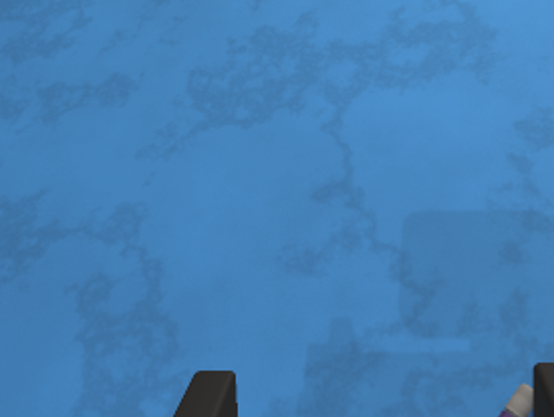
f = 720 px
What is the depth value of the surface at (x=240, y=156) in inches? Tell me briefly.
The camera depth at the surface at (x=240, y=156) is 13 in.

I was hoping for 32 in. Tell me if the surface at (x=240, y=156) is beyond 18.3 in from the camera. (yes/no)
no

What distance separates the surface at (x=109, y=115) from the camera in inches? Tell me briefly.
The camera depth at the surface at (x=109, y=115) is 14.3 in.

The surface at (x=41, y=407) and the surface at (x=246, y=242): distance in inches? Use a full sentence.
The direct distance between the surface at (x=41, y=407) and the surface at (x=246, y=242) works out to 3.8 in.

